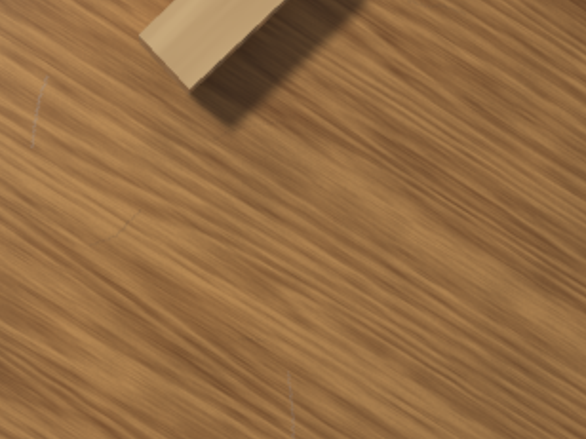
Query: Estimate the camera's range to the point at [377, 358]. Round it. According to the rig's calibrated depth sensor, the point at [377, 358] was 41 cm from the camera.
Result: 41 cm
